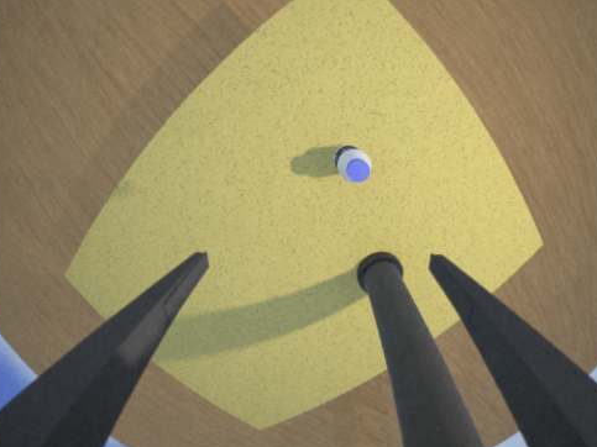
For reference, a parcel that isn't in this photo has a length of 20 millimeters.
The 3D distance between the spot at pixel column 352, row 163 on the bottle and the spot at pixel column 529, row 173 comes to 1610 millimeters.
